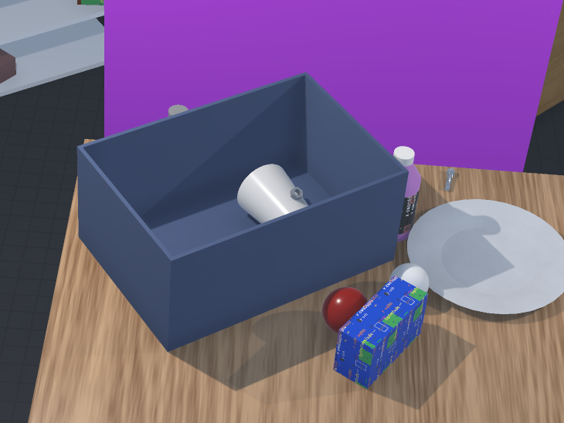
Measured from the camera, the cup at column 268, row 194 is 2.2 m away.
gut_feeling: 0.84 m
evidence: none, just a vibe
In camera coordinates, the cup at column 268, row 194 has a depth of 2.2 m.
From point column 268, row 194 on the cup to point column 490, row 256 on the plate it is 0.34 m.
